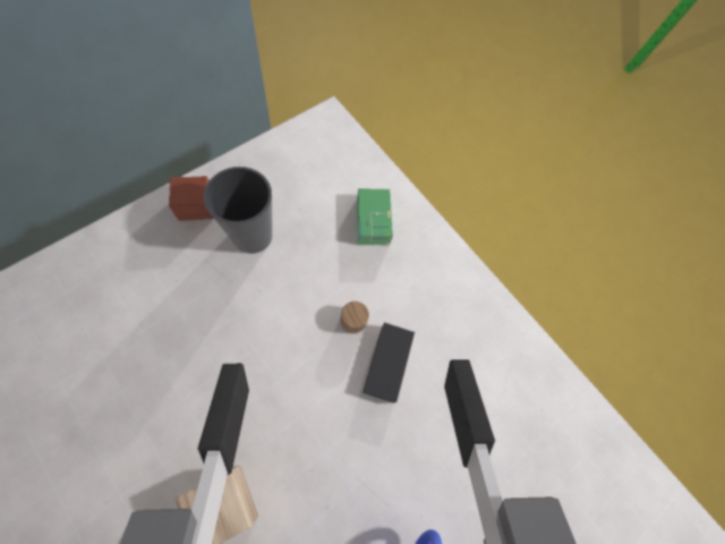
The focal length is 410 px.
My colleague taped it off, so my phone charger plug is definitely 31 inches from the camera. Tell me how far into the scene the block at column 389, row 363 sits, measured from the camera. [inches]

17 inches

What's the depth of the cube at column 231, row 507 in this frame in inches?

13.7 inches

